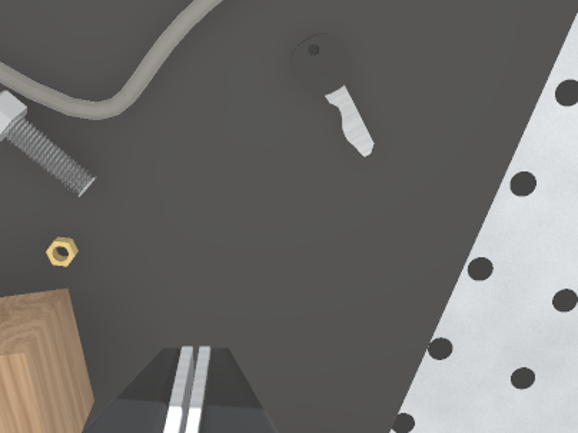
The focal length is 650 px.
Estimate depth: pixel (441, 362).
273 mm.
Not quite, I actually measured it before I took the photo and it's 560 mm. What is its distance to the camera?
560 mm.
